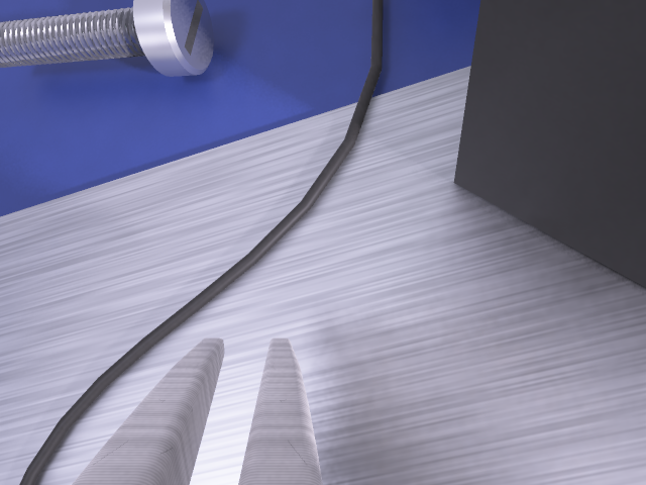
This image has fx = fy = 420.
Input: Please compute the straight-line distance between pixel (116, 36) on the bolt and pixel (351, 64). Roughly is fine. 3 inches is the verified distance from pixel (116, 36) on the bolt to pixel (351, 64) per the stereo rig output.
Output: 3 inches
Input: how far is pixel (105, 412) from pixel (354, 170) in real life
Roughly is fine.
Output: roughly 4 inches
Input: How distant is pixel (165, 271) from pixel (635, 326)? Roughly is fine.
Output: roughly 5 inches
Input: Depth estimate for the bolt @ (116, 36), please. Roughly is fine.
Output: roughly 5 inches
